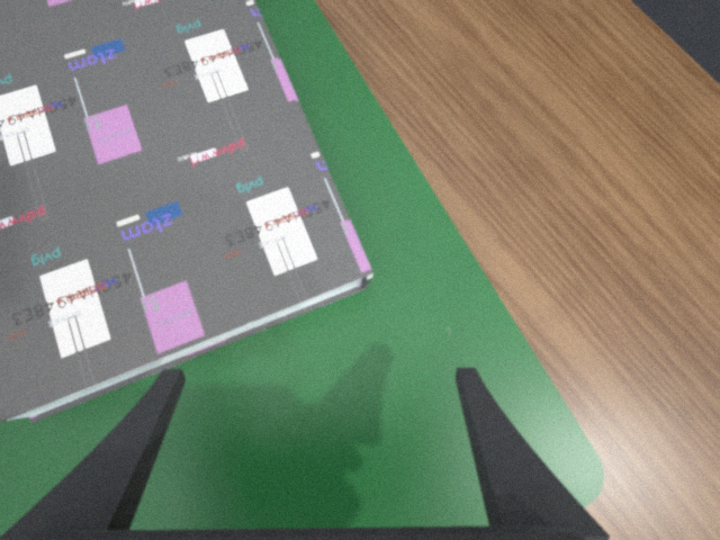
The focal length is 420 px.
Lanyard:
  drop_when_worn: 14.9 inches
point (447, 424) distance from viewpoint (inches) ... 6
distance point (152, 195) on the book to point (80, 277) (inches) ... 1.3
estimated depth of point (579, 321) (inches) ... 6.5
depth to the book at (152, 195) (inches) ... 5.5
